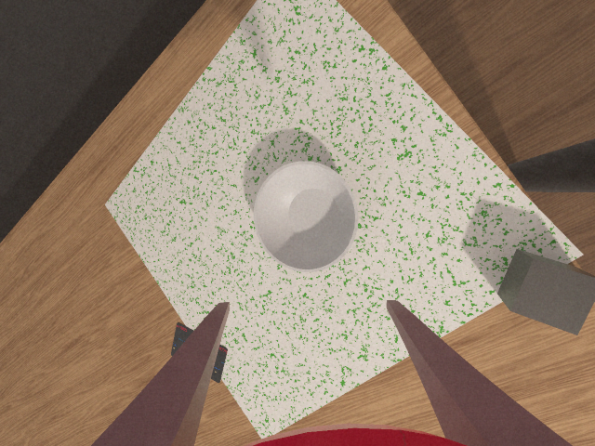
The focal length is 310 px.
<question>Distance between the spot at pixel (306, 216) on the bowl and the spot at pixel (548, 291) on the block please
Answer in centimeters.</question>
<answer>21.6</answer>
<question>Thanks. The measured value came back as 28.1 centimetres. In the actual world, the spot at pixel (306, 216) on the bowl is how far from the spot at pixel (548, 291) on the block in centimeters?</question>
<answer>28.1</answer>
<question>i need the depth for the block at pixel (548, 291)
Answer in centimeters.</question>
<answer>29.9</answer>
